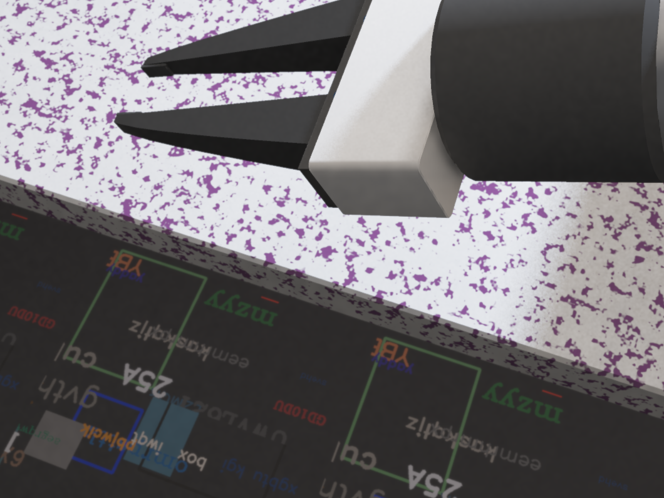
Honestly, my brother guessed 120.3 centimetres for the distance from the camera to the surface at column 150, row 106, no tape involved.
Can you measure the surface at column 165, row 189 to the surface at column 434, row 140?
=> 23 centimetres.
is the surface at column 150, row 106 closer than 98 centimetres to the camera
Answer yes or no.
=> Yes.
